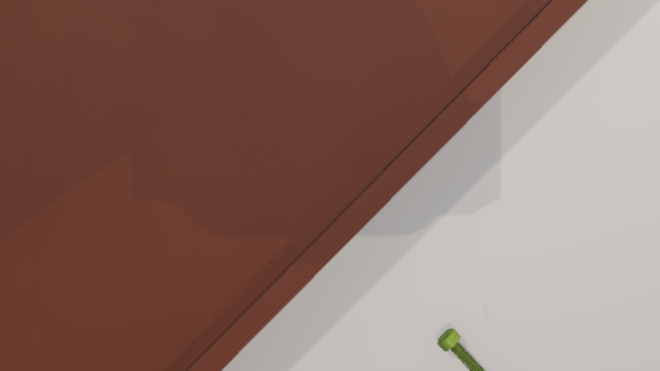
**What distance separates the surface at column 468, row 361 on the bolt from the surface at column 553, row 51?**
110 millimetres.

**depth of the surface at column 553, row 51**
209 millimetres.

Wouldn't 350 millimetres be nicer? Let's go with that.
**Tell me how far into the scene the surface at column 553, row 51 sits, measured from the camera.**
209 millimetres.

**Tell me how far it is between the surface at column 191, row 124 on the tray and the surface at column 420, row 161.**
81 millimetres.

